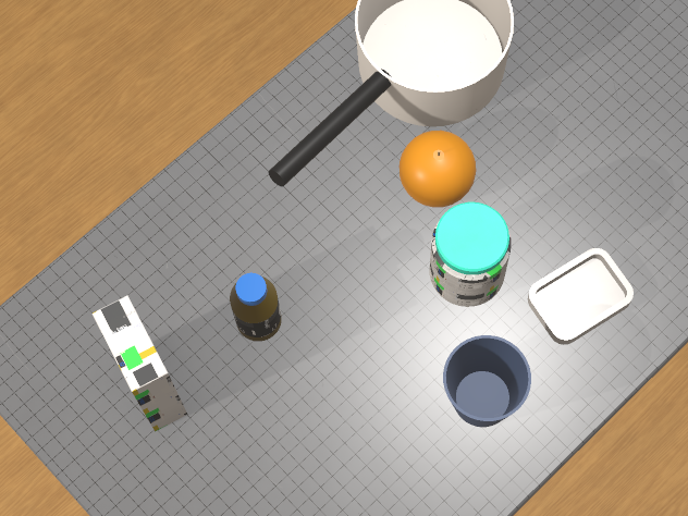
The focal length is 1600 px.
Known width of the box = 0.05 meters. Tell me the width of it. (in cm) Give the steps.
True span ≈ 5.0 cm (from the question)
No estimate is needed, so the answer is 5.0 cm.
